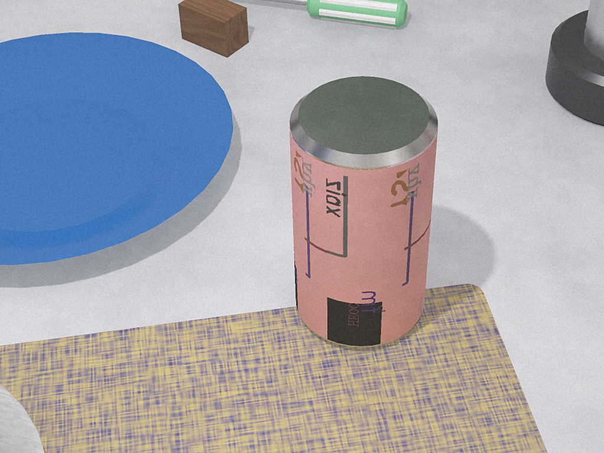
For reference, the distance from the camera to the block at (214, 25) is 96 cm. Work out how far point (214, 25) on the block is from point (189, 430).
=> 41.7 cm
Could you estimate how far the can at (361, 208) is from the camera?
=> 63 cm.
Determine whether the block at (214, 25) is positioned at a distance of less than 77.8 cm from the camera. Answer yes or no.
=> No.
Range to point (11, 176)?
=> Depth: 84.9 cm.
